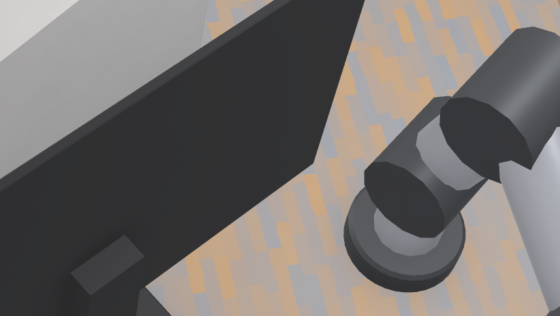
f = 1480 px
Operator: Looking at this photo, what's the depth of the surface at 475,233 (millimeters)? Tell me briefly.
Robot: Maybe 1560mm.
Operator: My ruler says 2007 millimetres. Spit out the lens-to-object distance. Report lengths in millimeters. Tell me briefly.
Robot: You said it's 2007mm.
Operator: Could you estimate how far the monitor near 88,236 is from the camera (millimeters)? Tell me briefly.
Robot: 1461mm from the camera.
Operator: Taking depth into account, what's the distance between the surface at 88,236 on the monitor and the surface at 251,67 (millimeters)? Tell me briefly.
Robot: It comes to 231mm.
